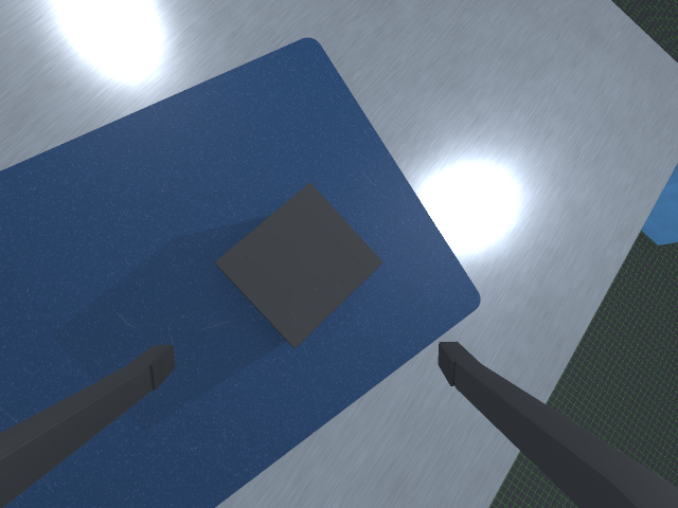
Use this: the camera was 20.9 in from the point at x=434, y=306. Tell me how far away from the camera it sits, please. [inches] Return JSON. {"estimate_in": 20.9}
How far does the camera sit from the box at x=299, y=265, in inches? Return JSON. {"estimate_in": 15.4}
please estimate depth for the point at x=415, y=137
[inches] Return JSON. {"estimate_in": 22.3}
